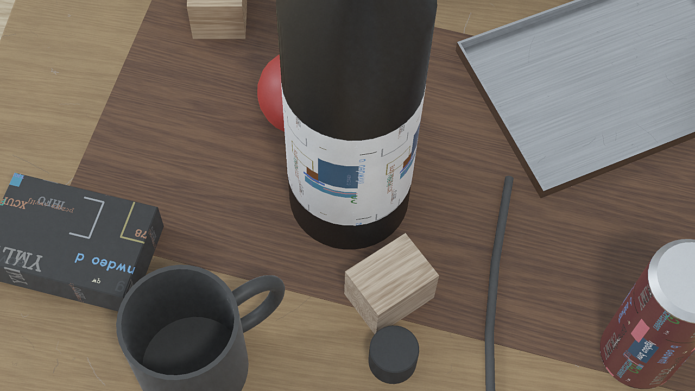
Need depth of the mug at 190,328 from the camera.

74 centimetres

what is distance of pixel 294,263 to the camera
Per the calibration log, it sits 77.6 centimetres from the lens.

77.6 centimetres

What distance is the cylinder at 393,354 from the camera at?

71.9 centimetres

